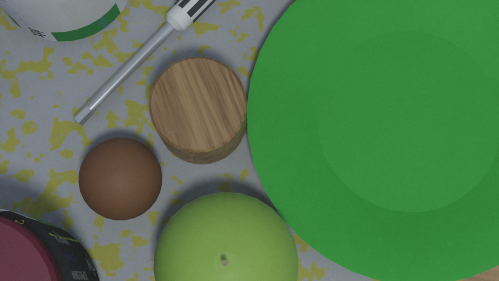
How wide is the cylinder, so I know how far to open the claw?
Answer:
4.8cm.
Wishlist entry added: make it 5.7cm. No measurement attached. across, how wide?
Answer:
4.8cm.
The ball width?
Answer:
4.2cm.
